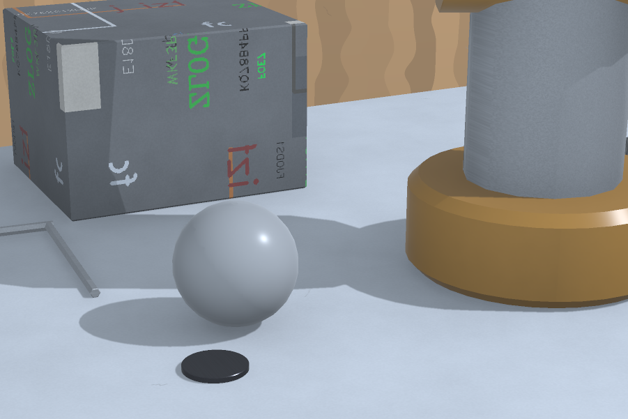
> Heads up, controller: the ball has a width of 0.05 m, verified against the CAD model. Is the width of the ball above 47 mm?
yes
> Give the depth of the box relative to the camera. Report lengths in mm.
691 mm
